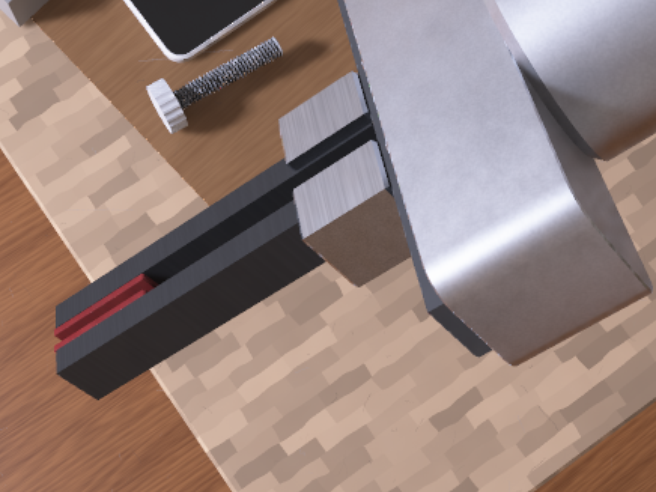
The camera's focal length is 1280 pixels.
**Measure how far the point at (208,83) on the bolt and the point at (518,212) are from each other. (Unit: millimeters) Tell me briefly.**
Straight line: 429 mm.

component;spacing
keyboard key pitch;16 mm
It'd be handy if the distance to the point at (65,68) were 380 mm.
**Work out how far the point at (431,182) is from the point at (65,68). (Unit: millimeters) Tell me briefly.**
About 448 mm.

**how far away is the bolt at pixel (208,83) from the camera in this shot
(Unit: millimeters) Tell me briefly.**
Depth: 686 mm.

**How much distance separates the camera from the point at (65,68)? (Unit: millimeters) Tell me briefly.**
The depth is 705 mm.

